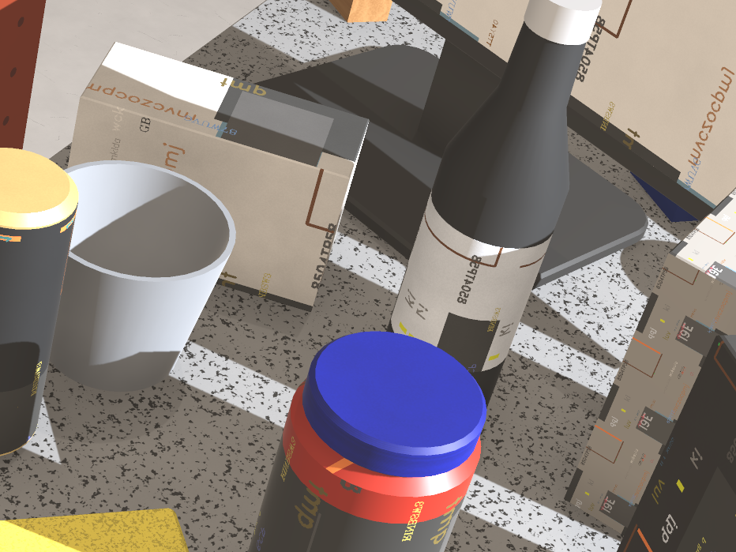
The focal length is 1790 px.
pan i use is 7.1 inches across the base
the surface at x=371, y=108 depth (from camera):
42.7 inches.
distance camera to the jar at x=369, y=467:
25.4 inches.
